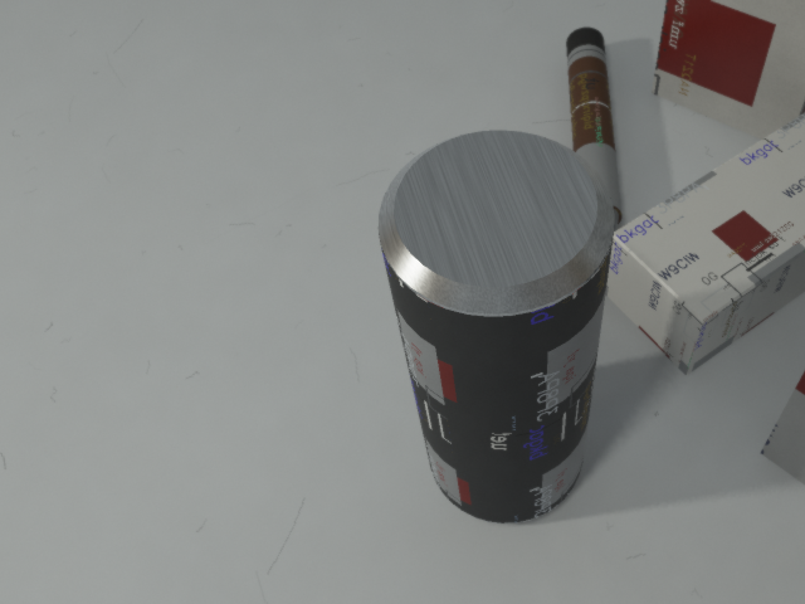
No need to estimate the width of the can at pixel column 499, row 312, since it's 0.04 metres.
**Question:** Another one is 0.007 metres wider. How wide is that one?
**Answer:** Going by the figure you gave, it's 0.047 metres.

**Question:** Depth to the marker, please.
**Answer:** Depth: 0.298 metres.

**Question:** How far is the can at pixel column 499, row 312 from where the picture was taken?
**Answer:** Depth: 0.146 metres.

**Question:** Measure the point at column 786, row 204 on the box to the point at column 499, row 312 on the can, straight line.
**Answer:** It comes to 0.139 metres.

